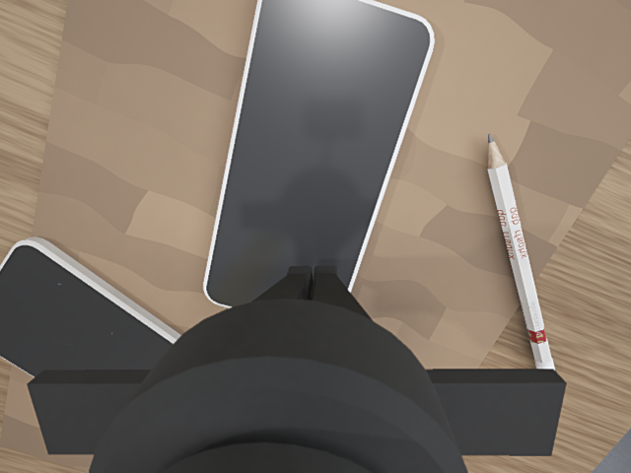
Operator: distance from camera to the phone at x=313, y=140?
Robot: approx. 15.8 cm
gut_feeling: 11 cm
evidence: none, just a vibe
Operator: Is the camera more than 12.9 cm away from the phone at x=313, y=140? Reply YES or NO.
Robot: YES
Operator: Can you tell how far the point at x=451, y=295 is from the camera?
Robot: approx. 18.7 cm
